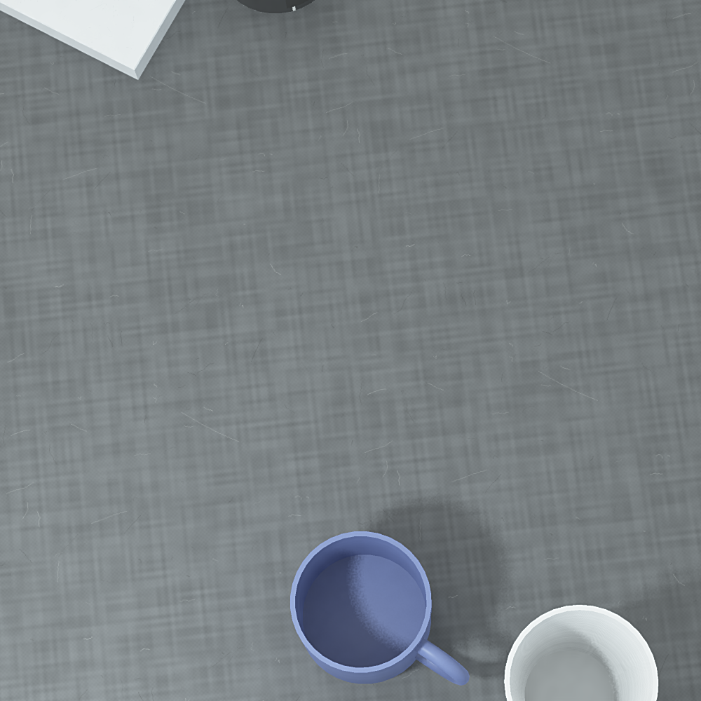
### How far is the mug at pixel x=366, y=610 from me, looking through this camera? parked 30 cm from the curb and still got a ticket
139 cm.

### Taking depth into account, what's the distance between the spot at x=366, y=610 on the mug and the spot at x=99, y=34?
43 cm.

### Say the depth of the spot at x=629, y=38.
148 cm.

